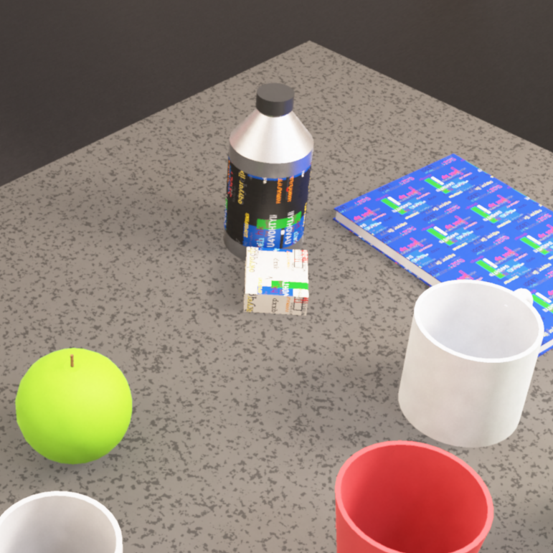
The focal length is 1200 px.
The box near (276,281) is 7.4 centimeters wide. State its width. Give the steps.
Real size: about 7.4 cm (given)
So the width is 7.4 cm.
